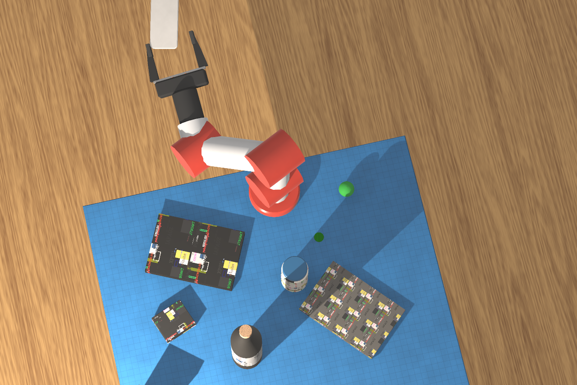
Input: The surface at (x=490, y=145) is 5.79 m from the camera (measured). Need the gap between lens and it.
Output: 5.79 m.
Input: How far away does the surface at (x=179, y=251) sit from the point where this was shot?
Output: Approximately 4.76 m.
